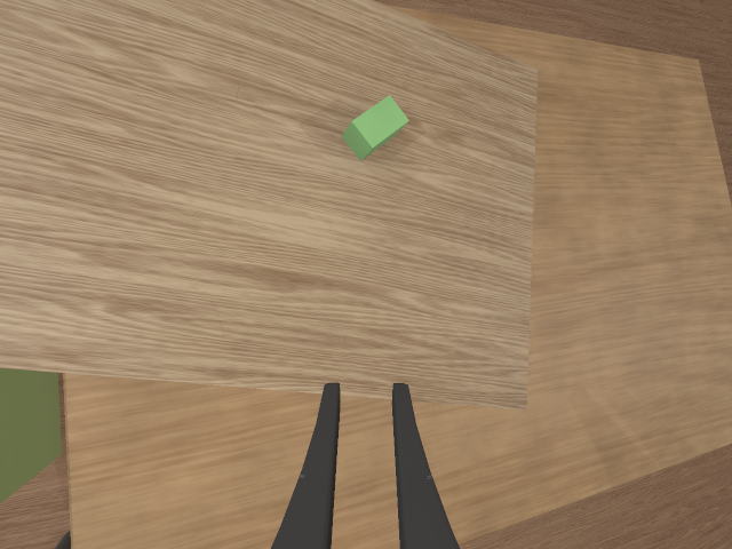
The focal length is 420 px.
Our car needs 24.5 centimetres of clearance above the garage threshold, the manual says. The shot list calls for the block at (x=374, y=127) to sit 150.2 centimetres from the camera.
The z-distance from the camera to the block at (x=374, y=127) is 39.5 centimetres.
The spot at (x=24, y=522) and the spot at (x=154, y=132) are 114.4 centimetres apart.
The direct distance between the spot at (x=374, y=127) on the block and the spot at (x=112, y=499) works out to 36.6 centimetres.
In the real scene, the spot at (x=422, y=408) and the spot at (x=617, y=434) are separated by 25.4 centimetres, point to point.
